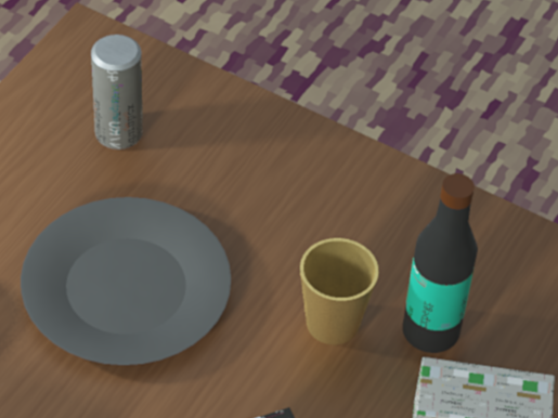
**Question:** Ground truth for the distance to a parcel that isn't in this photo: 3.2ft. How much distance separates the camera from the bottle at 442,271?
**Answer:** 5.8ft

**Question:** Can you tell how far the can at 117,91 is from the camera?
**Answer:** 6.4ft

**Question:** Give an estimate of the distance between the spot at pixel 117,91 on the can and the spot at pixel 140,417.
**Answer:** 1.2ft

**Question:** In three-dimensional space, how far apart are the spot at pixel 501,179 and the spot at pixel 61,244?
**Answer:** 4.8ft

